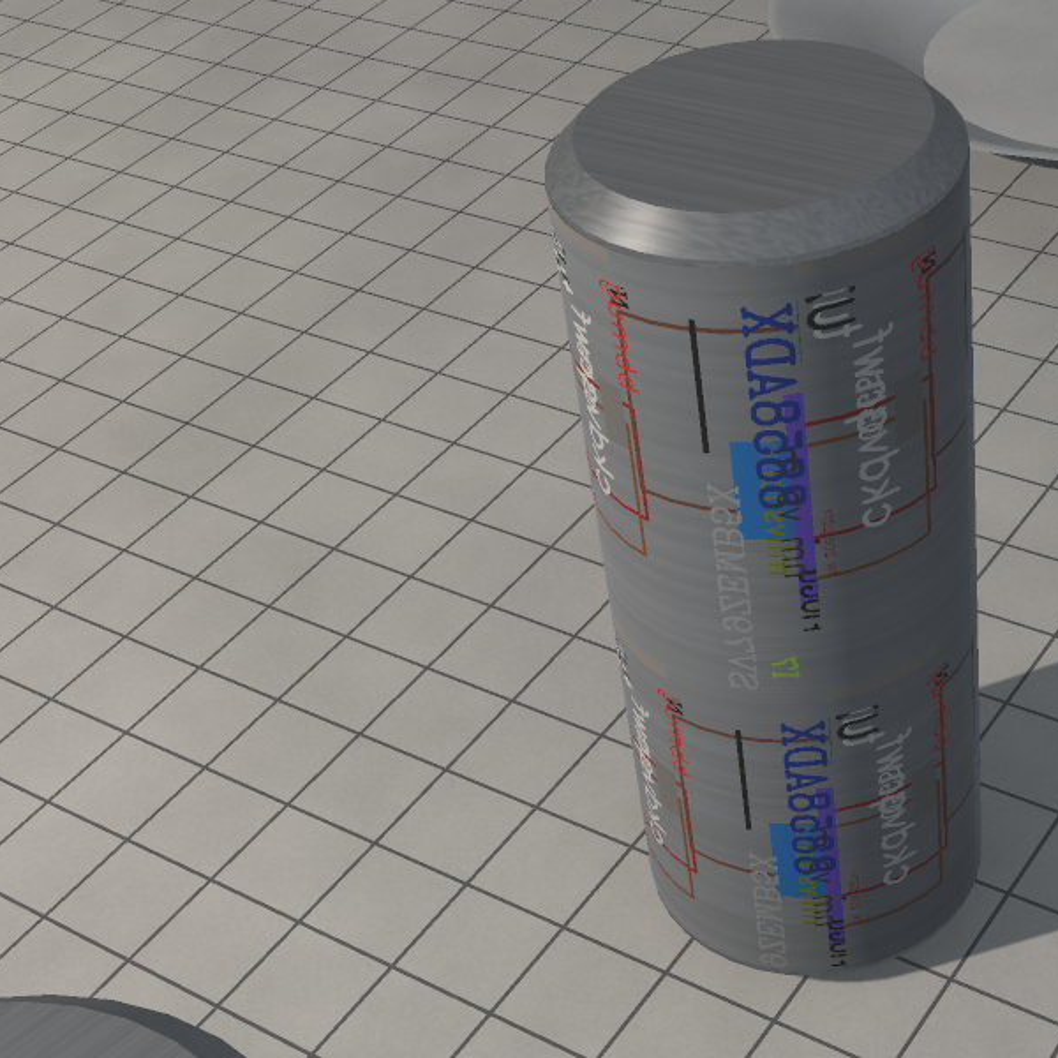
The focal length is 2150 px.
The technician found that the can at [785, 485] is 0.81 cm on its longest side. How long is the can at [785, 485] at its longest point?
About 13.8 cm, going by the photo. Is 0.81 cm a typo?

